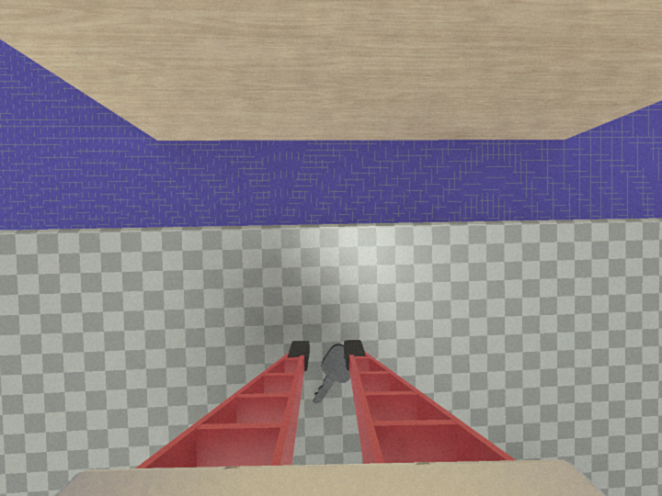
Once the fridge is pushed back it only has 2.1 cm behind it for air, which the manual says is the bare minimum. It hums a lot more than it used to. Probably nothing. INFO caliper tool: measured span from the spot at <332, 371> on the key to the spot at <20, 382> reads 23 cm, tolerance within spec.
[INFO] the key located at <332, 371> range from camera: 22.8 cm
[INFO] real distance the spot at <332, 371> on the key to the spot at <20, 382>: 23 cm
